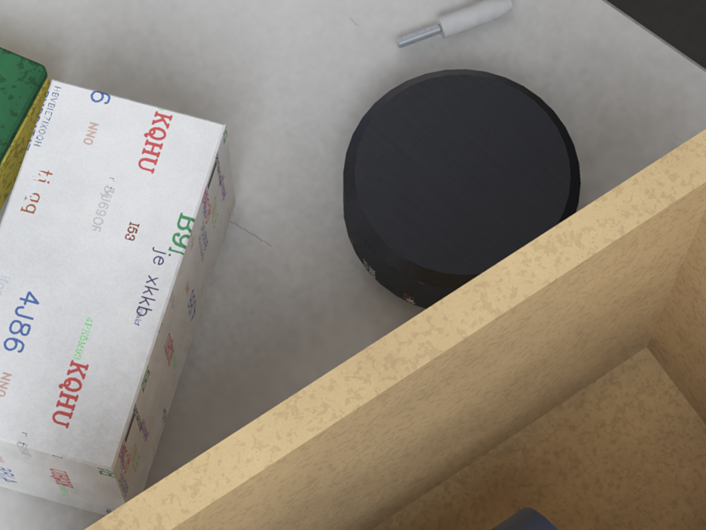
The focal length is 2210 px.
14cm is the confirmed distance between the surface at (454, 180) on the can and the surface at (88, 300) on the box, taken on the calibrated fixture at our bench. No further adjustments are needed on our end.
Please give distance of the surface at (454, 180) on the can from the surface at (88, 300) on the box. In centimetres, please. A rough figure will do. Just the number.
14
